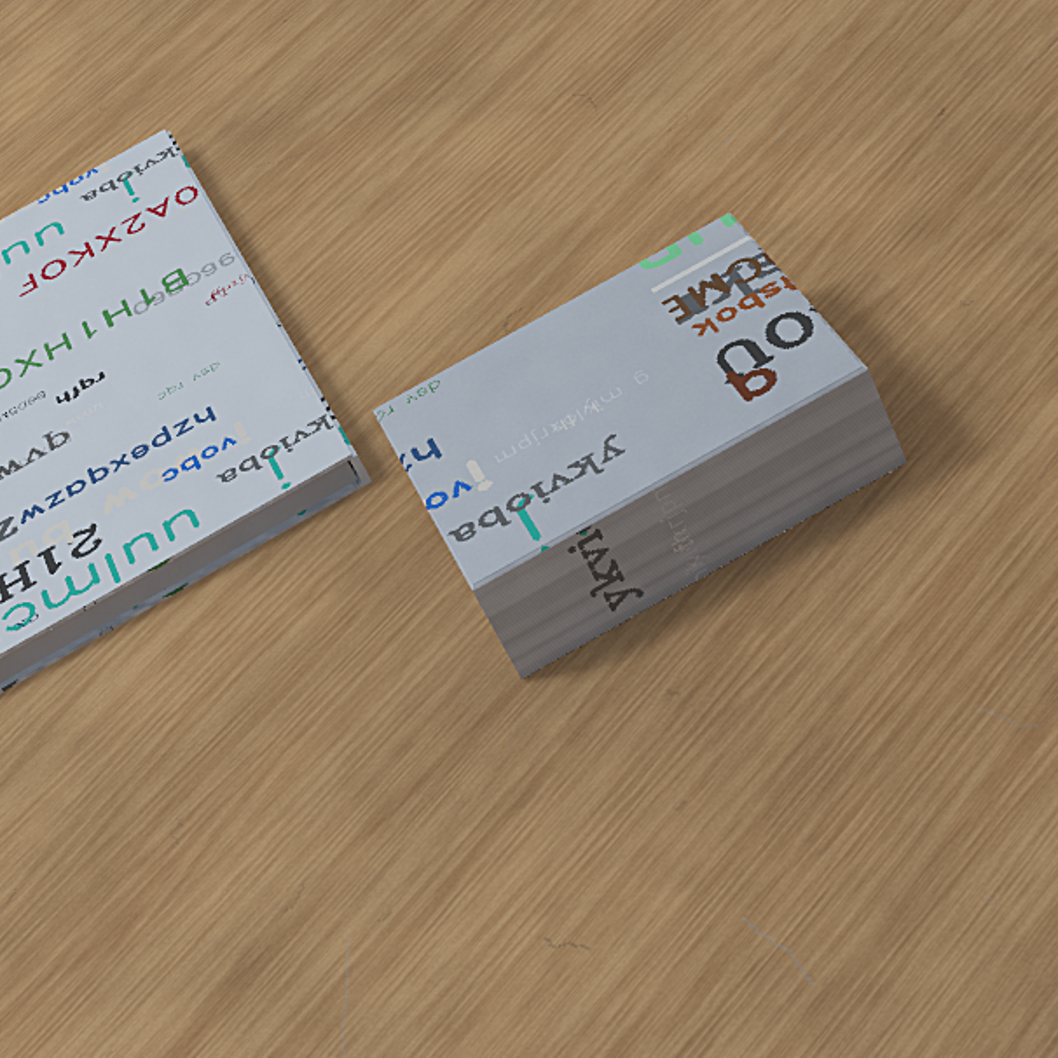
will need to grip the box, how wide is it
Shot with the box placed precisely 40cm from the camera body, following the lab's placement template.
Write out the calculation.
Distance from the camera = 40.0 cm (from the question)
Edges: (448, 544), (833, 330)
Size in the image = √((833 - 448)² + (544 - 330)²) = 440 px
Focal length ≈ 2790 px
True size = distance from the camera · size in the image / focal length = 40.0 · 440 / 2790 = 6.3 cm
